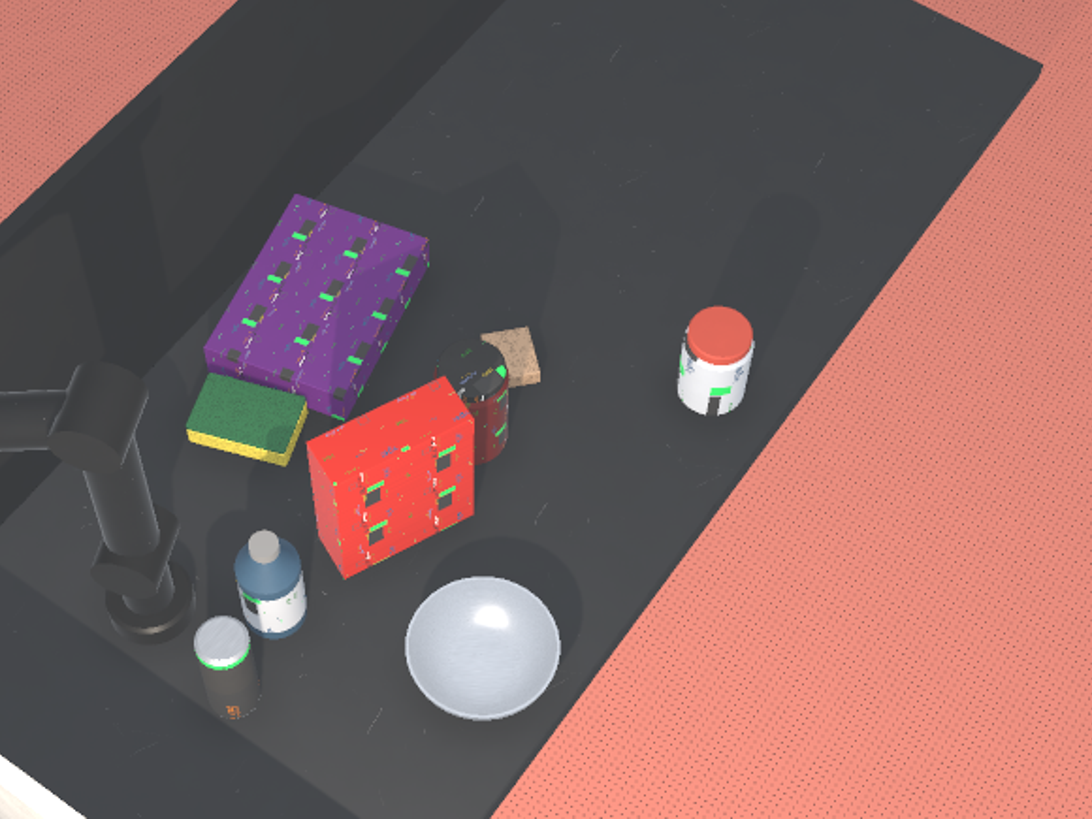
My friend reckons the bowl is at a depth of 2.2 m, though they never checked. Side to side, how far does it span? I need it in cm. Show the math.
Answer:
Depth ~ 202.8 cm
Edges: (405, 648), (558, 648)
Apparent size = 558 - 405 = 153 px
Focal length ~ 2000 px
Actual size = depth * apparent size / focal length = 202.8 * 153 / 2000 = 15.5 cm
